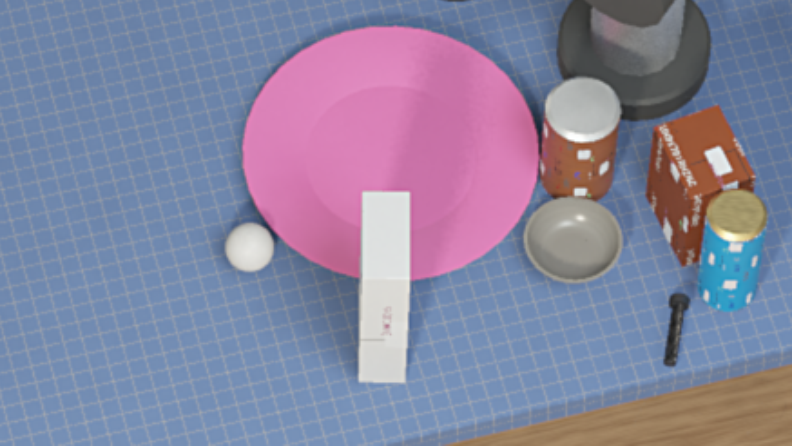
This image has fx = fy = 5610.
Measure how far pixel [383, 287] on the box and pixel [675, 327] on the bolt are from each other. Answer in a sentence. The segment joining pixel [383, 287] on the box and pixel [675, 327] on the bolt has a length of 1 foot.
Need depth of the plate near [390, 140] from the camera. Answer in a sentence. The camera is separated from the plate near [390, 140] by 16.6 feet.
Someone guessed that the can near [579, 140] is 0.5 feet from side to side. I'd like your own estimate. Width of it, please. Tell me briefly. The true width of the can near [579, 140] is 0.2 feet.
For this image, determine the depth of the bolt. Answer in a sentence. The distance from the camera to the bolt is 16.2 feet.
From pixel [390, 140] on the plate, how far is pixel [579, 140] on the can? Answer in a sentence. Measured in 3D, the distance from pixel [390, 140] on the plate to pixel [579, 140] on the can is 0.7 feet.
